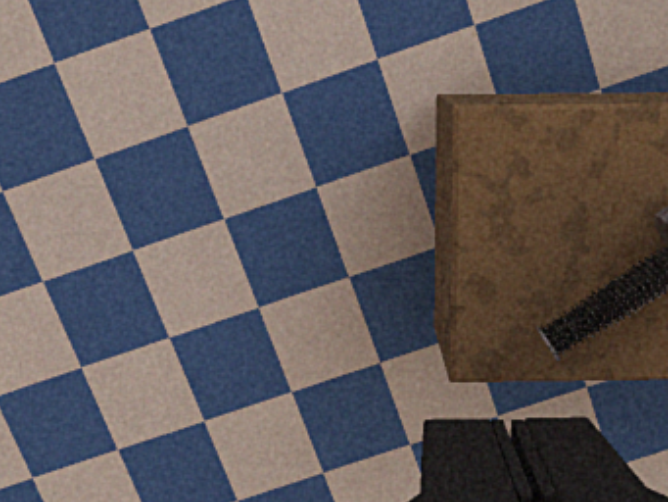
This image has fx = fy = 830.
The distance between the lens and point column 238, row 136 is 14.6 centimetres.
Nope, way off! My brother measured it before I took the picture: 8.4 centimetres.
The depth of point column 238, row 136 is 8.4 centimetres.
